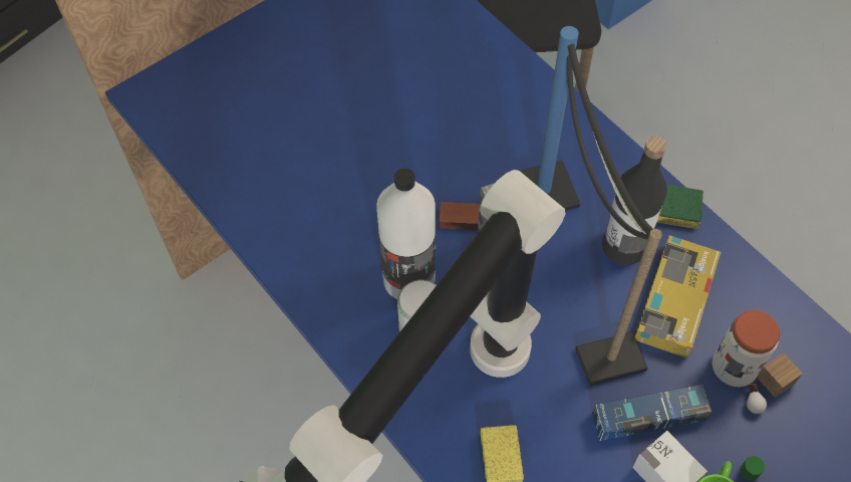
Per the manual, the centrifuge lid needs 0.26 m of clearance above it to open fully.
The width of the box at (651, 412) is 0.05 m.
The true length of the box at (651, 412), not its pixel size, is 0.18 m.
